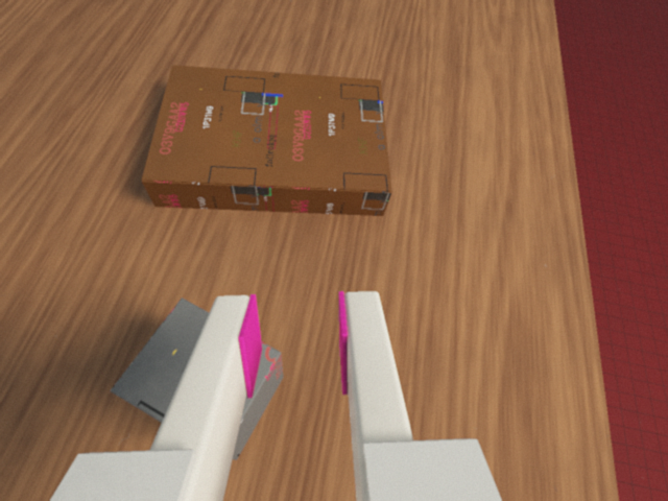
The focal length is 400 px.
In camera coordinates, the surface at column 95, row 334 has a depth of 28.2 cm.
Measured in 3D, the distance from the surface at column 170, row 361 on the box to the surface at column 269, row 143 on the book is 19.5 cm.
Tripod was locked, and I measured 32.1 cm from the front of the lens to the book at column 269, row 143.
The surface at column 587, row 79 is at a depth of 160.8 cm.
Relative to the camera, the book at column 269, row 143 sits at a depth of 32.1 cm.
